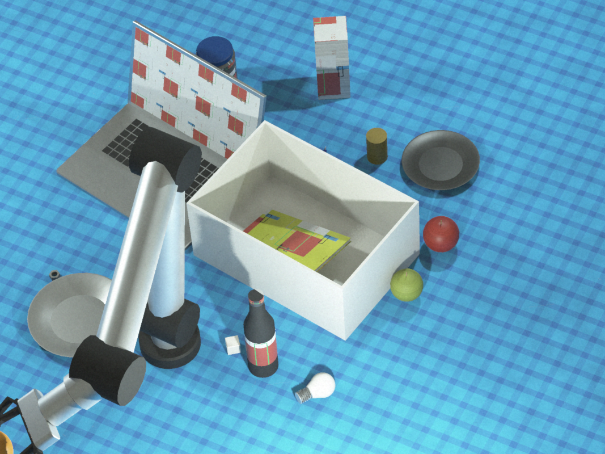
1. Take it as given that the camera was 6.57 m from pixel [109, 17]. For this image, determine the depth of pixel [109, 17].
6.57 m.
